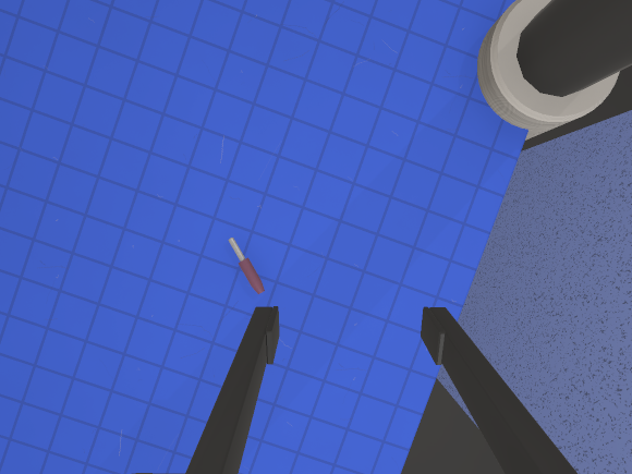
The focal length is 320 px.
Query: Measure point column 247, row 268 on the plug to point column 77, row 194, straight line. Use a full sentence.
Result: Point column 247, row 268 on the plug and point column 77, row 194 are 0.132 m apart.
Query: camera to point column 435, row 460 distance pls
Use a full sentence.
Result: The camera is separated from point column 435, row 460 by 1.147 m.
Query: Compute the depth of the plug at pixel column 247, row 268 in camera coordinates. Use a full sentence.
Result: Relative to the camera, the plug at pixel column 247, row 268 sits at a depth of 0.222 m.
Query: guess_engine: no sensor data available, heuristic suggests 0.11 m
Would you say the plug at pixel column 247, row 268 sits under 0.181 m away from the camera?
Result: No
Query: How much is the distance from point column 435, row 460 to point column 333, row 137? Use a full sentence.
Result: The direct distance between point column 435, row 460 and point column 333, row 137 works out to 1.35 m.
